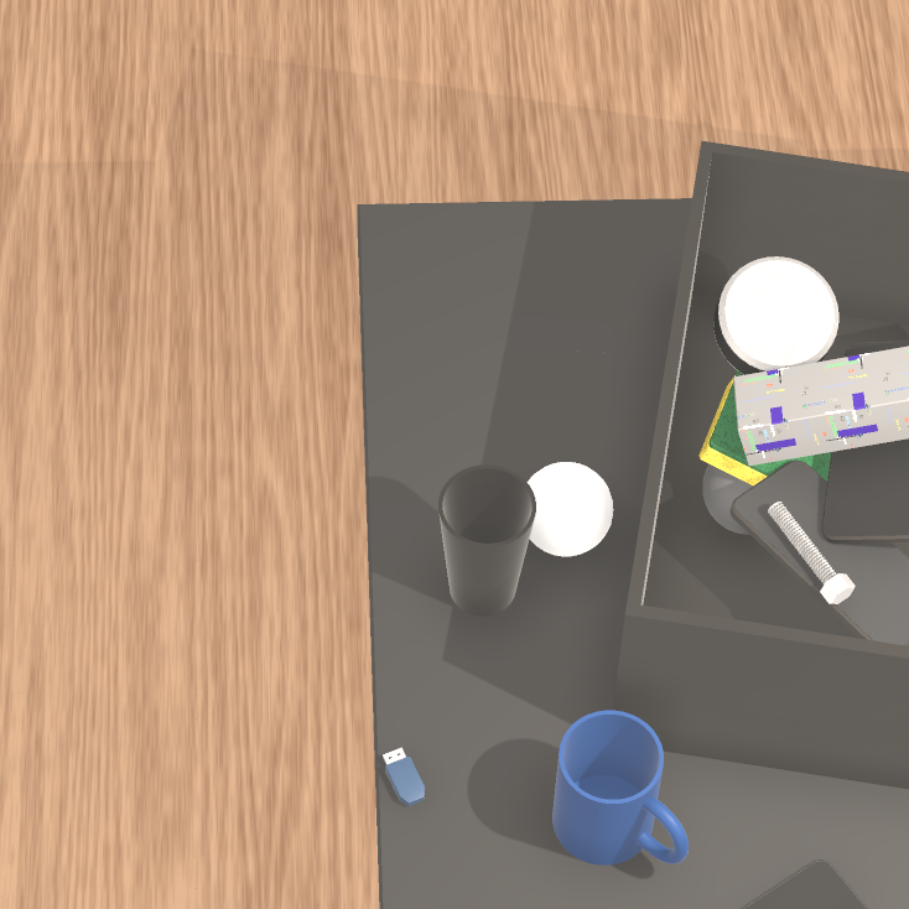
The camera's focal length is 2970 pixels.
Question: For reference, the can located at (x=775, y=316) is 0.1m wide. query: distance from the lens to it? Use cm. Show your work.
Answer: Physical size ≈ 10.0 cm (your figure)
Edge pixels: (714, 323), (836, 302)
Size in pixels = √((836 - 714)² + (323 - 302)²) = 124 px
Depth = focal length × physical size / size in pixels = 2970 × 10.0 / 124 = 239.5 cm
